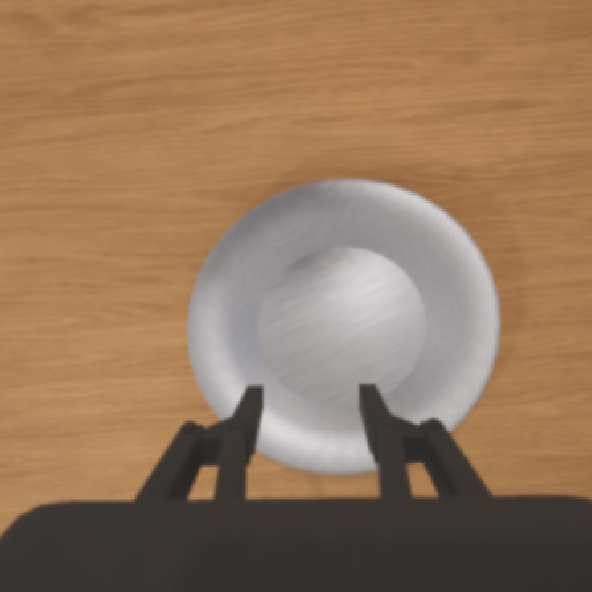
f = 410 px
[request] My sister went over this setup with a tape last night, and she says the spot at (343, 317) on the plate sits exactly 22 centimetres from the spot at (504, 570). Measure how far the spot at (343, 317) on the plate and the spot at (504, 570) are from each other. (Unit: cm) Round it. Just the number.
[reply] 22
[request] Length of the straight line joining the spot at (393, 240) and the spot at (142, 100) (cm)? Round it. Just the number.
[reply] 18
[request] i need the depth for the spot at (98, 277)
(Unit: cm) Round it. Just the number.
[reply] 28
